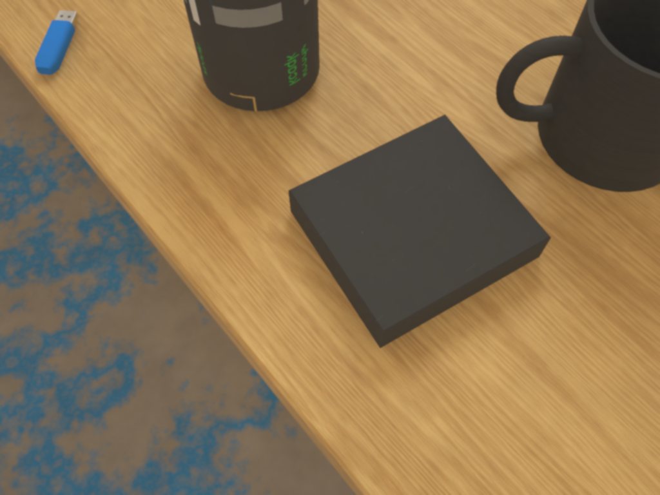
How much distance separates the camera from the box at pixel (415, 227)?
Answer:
approximately 33.9 centimeters
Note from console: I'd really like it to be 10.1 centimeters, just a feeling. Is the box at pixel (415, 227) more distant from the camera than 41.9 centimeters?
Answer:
no
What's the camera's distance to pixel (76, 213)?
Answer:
approximately 111 centimeters
